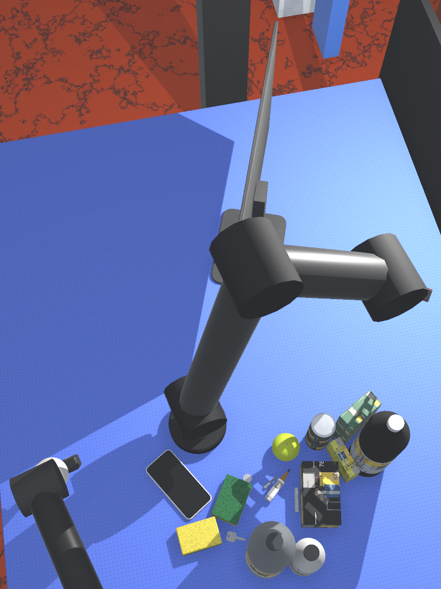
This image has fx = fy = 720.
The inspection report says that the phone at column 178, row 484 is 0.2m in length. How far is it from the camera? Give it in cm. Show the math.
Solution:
Real size = 20.0 cm (given)
Opposite edges: (156, 459), (200, 509)
Apparent size = √((200 - 156)² + (509 - 459)²) = 67 px
Depth = focal length · real size / apparent size = 720 · 20.0 / 67 = 214.9 cm
